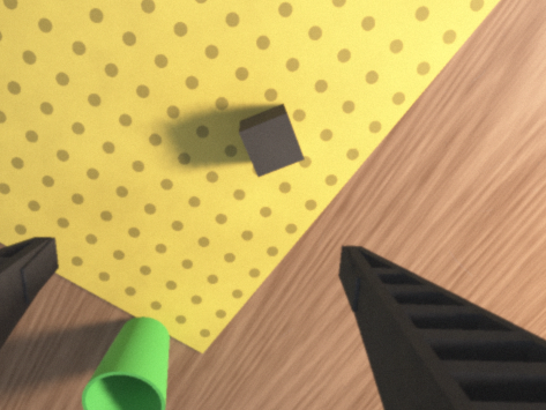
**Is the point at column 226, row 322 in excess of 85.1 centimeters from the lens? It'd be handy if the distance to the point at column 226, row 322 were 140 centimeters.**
No

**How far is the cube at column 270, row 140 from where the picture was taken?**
Roughly 32.9 centimeters

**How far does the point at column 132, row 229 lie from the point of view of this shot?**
Roughly 39.1 centimeters

